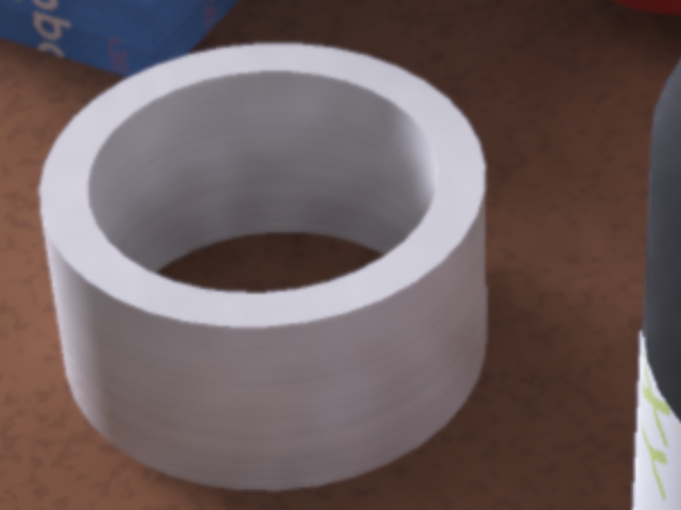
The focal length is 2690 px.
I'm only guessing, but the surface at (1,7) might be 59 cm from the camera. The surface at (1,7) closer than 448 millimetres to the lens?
no
